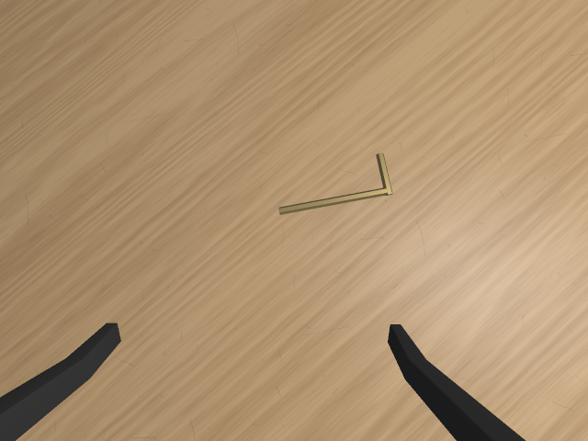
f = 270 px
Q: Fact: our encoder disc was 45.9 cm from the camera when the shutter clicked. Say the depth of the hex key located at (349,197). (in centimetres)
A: 20.5 cm
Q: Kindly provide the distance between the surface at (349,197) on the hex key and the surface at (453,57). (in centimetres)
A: 14.5 cm
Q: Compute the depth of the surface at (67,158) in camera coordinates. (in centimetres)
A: 22.4 cm
